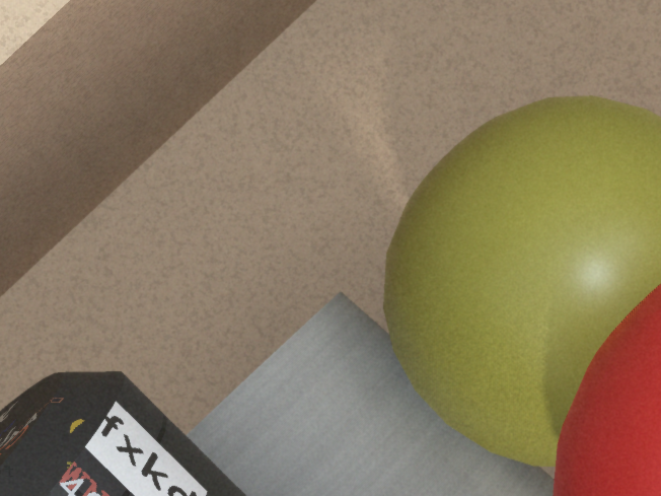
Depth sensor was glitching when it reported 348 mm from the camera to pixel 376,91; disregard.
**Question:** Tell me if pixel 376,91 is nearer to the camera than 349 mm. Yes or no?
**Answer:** no

